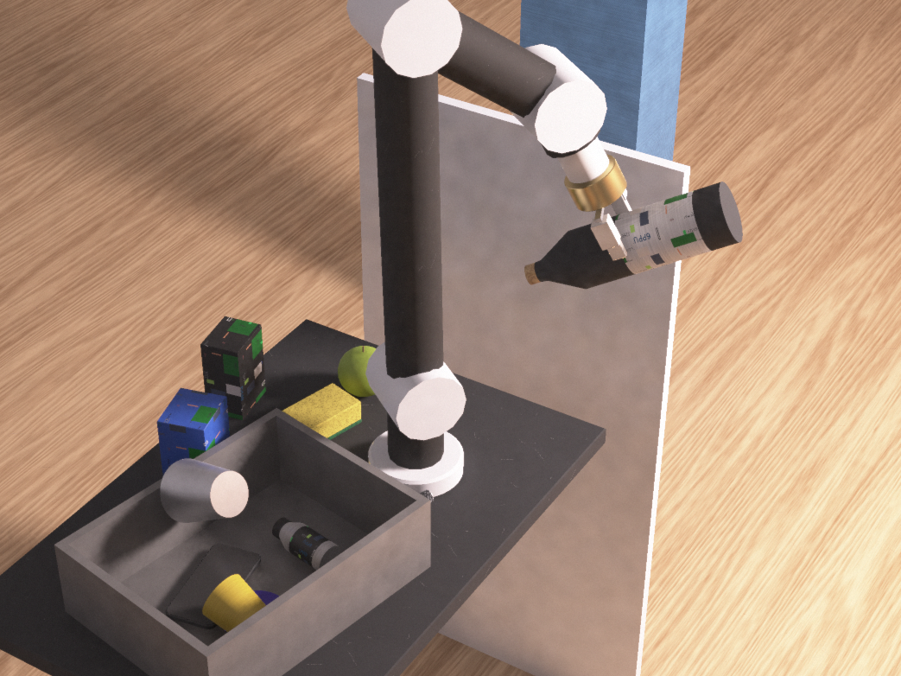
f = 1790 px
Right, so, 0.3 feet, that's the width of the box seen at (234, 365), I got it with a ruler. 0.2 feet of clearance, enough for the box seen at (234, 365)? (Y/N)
N

